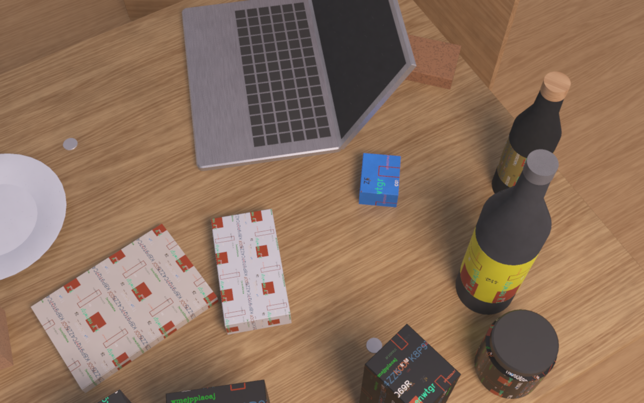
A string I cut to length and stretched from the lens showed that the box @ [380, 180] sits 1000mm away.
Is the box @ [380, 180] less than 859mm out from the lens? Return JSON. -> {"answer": false}
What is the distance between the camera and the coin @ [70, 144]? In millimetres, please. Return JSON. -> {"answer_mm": 1069}
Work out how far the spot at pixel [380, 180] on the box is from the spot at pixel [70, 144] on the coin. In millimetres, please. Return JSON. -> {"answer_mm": 444}
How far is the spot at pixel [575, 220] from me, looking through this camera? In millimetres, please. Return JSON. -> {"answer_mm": 1007}
